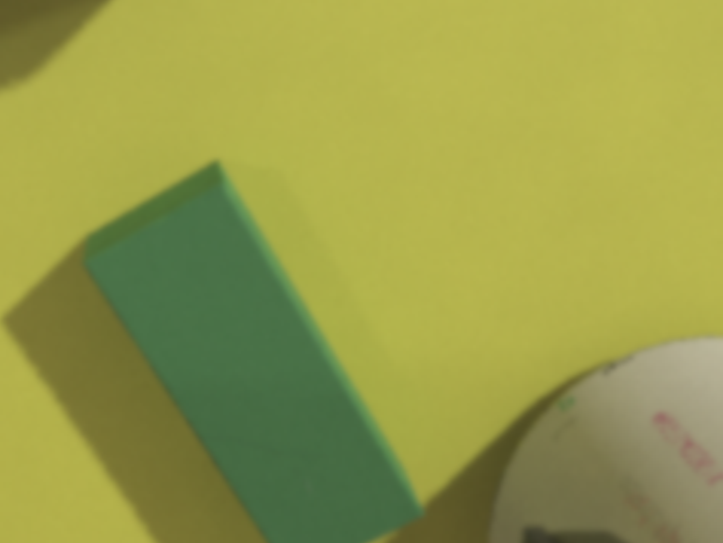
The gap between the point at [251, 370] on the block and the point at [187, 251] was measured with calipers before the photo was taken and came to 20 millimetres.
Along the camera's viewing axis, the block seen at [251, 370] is 166 millimetres out.
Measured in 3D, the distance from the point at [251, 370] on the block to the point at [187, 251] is 20 millimetres.
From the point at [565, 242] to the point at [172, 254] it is 62 millimetres.
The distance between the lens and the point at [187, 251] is 158 millimetres.
